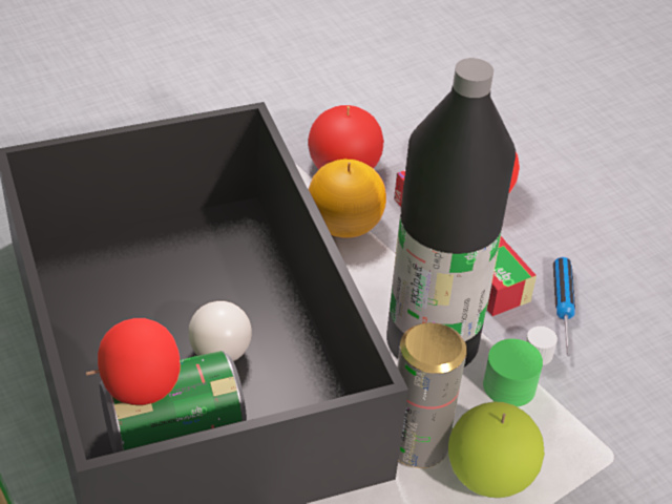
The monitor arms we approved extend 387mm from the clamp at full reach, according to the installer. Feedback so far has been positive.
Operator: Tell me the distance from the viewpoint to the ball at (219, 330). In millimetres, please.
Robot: 1112
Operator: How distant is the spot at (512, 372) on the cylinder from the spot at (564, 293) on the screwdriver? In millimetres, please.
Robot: 136
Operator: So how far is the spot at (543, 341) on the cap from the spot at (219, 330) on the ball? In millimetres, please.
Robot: 297
